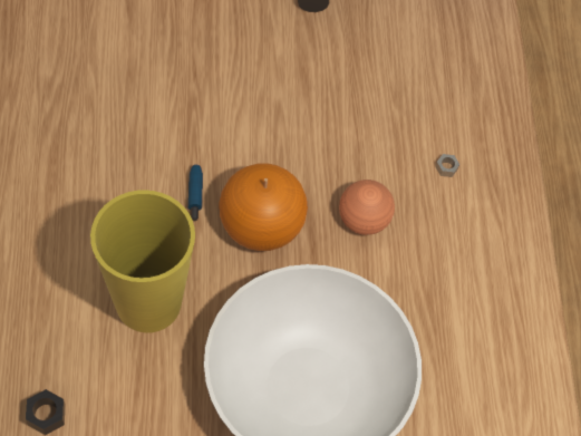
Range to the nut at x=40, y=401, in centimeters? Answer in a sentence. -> The camera is separated from the nut at x=40, y=401 by 86.2 centimeters.
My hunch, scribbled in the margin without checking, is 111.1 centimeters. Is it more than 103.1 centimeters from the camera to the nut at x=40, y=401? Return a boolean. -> False
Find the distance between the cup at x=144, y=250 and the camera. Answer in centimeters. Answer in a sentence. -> In camera coordinates, the cup at x=144, y=250 has a depth of 89.1 centimeters.
